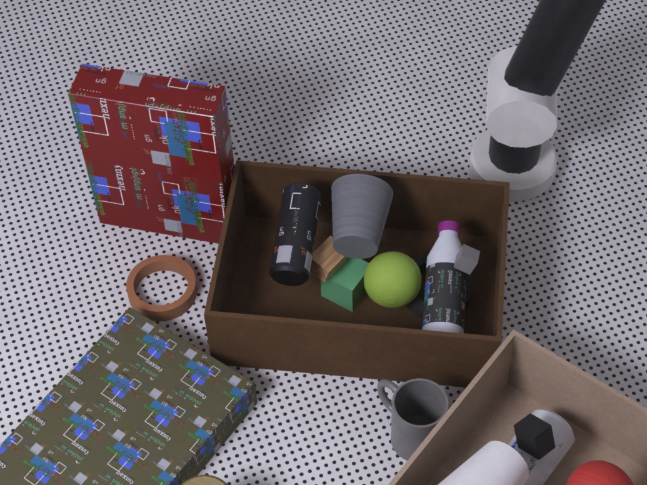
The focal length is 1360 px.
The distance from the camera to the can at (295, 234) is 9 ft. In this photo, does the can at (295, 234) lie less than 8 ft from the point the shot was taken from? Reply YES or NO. NO
